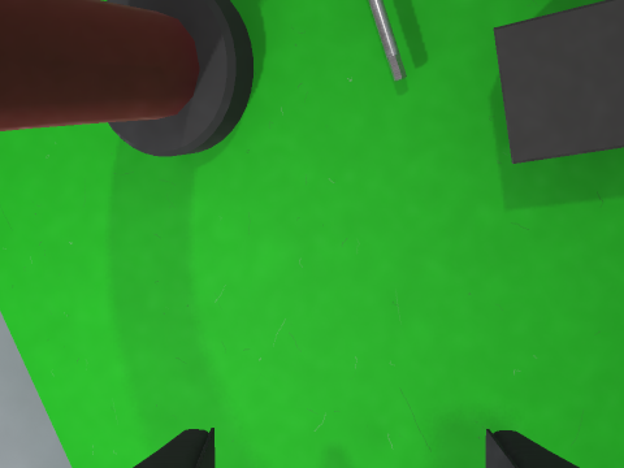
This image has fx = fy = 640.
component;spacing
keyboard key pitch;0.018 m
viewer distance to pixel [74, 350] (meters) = 0.402
